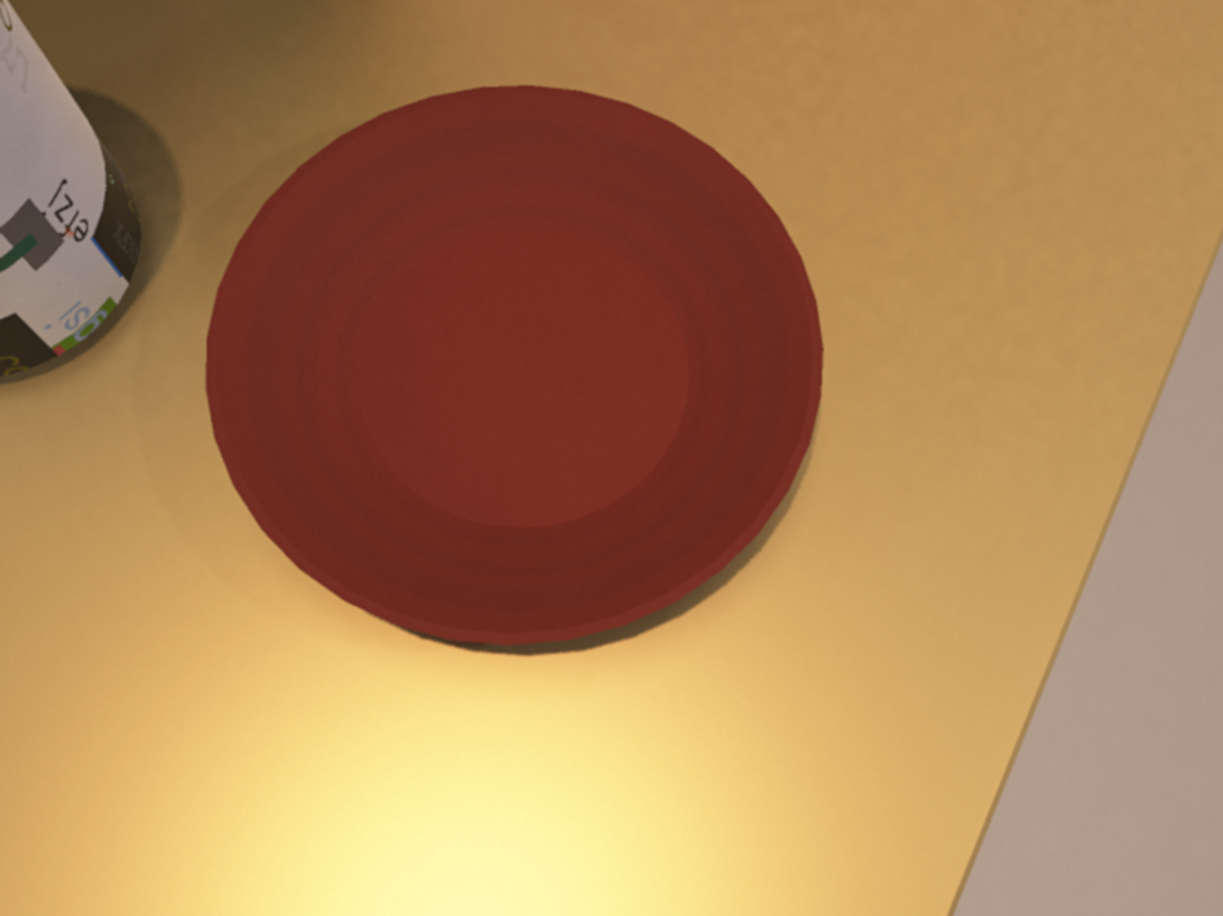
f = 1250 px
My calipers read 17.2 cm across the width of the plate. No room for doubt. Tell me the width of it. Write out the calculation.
Physical size = 17.2 cm (your figure)
No estimate is needed, so the answer is 17.2 cm.
